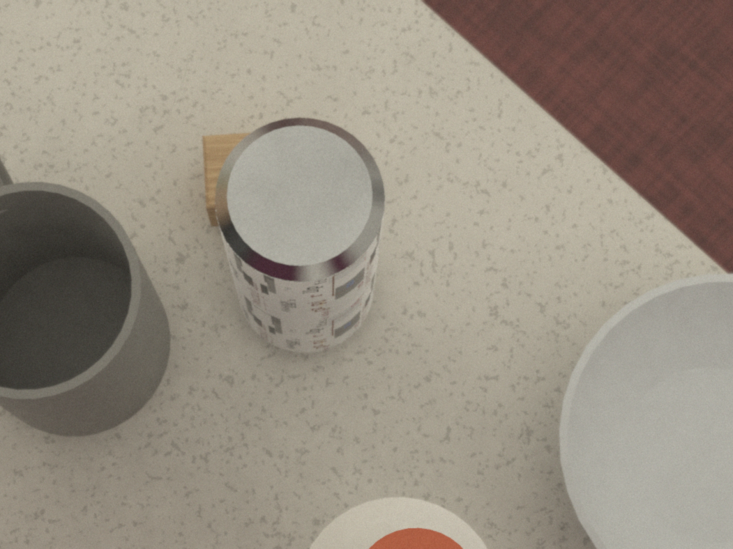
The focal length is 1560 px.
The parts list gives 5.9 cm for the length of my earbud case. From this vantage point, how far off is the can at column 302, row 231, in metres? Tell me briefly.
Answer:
Around 0.479m.
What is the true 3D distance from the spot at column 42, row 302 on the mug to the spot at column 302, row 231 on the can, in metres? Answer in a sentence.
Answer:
The distance is about 0.166m.
